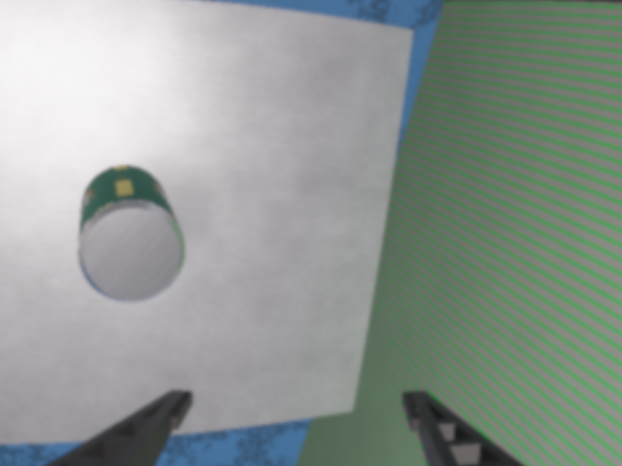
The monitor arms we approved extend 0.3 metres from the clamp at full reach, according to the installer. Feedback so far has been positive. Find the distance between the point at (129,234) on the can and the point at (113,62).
The direct distance between the point at (129,234) on the can and the point at (113,62) works out to 0.153 metres.

